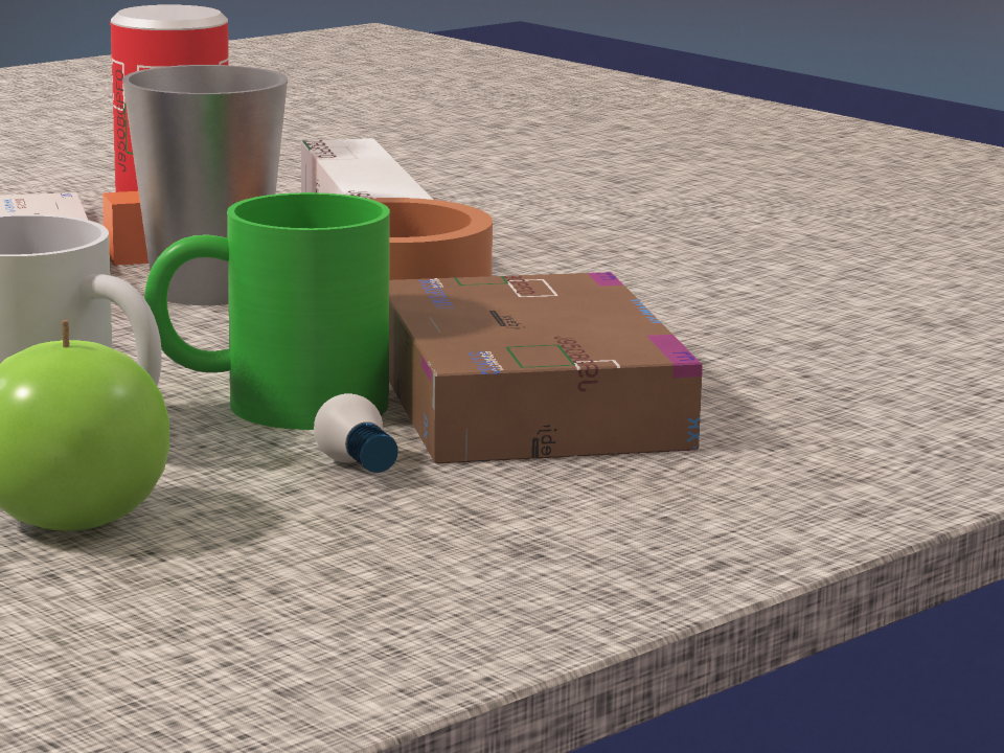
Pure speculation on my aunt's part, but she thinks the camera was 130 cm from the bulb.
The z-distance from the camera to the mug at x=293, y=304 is 105 cm.
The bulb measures 2.8 cm across.
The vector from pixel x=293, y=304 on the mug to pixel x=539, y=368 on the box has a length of 11.1 cm.
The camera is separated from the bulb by 100 cm.
